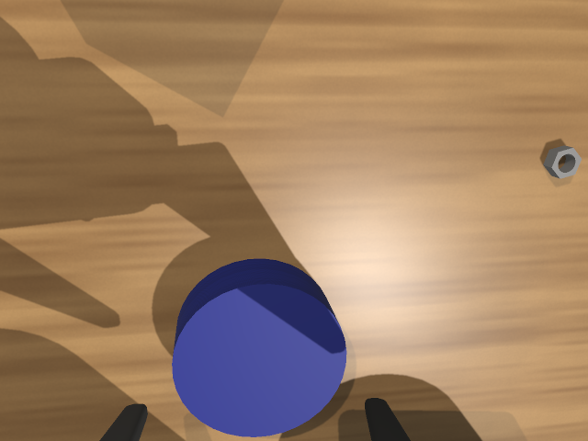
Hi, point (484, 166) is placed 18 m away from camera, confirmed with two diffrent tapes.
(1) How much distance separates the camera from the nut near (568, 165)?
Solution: Roughly 17.9 centimetres
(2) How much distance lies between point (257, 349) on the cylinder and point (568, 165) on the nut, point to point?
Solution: Roughly 12.3 centimetres
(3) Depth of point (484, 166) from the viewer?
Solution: It looks closer to 17.7 centimetres, so I'd double-check that 18 m.
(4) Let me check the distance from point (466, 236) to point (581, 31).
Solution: Roughly 7.6 centimetres
